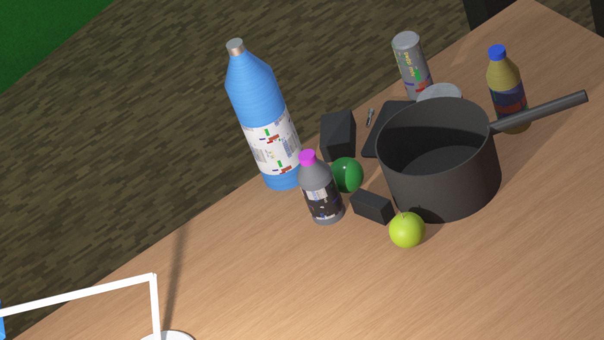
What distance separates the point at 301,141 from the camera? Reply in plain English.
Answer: The point at 301,141 has a depth from the camera of 4.24m.
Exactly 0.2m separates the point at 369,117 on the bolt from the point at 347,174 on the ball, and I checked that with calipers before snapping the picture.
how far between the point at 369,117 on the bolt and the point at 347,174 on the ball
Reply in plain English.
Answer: The segment joining the point at 369,117 on the bolt and the point at 347,174 on the ball has a length of 0.2m.
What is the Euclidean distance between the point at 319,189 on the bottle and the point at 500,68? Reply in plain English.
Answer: Straight-line distance, the point at 319,189 on the bottle to the point at 500,68: 0.37m.
